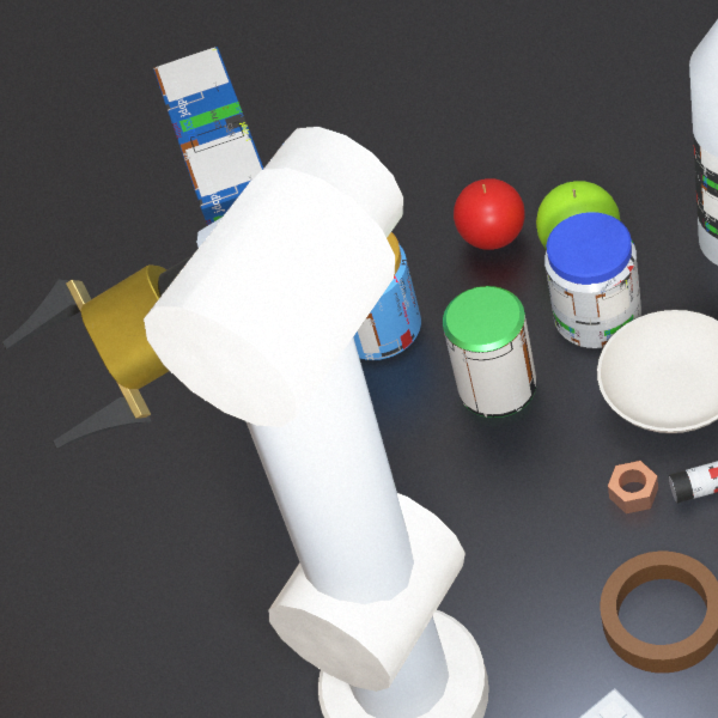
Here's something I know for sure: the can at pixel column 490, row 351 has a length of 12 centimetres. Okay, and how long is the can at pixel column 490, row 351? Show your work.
True size ≈ 12.0 cm (as stated)
No estimate is needed, so the answer is 12.0 cm.
